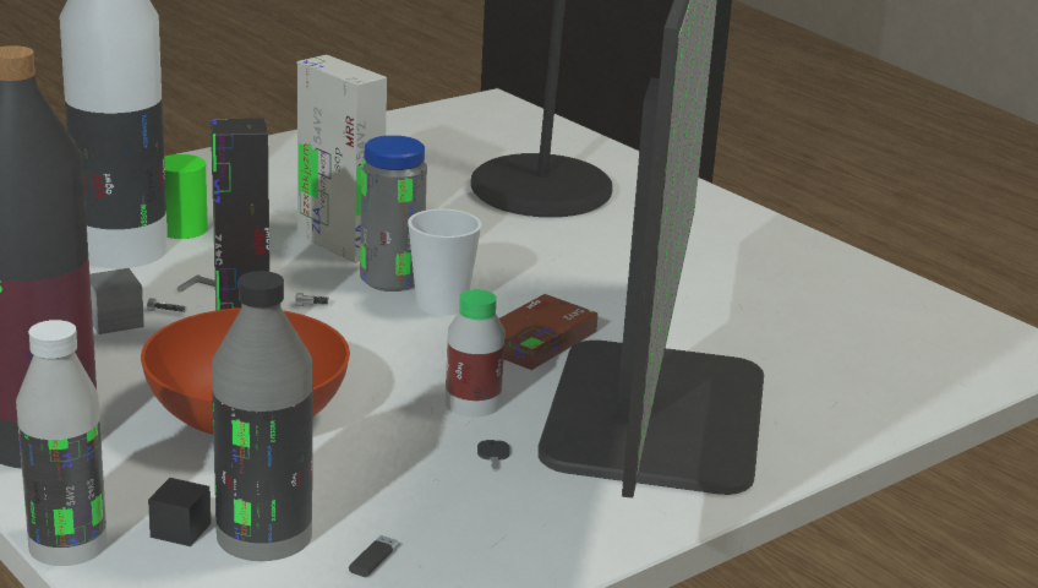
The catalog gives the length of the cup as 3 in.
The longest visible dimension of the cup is 3 in.
